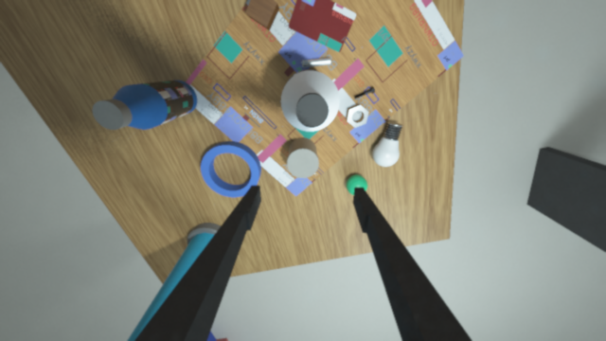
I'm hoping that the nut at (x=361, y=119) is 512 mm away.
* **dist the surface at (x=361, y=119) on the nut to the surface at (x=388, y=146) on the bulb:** 64 mm
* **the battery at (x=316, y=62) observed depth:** 338 mm
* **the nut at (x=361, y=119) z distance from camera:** 376 mm
